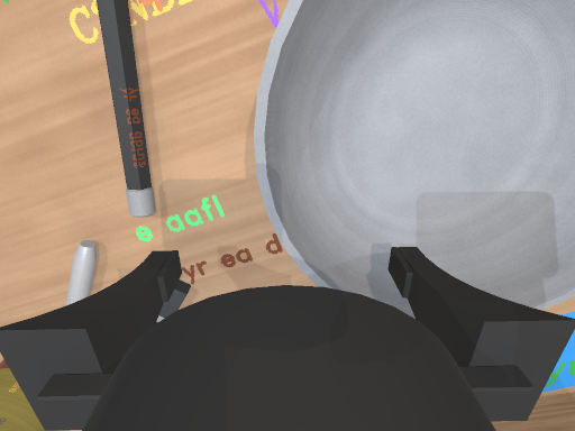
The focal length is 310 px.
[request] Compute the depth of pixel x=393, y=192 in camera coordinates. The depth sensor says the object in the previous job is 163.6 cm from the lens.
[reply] The camera is separated from pixel x=393, y=192 by 13 cm.
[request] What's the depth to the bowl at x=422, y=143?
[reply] Seen from the camera, the bowl at x=422, y=143 lies at a depth of 12.2 cm.
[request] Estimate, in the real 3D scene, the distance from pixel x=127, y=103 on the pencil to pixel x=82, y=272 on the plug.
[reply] Pixel x=127, y=103 on the pencil and pixel x=82, y=272 on the plug are 8 cm apart.
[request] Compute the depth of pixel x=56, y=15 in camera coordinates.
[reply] The distance between the lens and pixel x=56, y=15 is 10.8 cm.
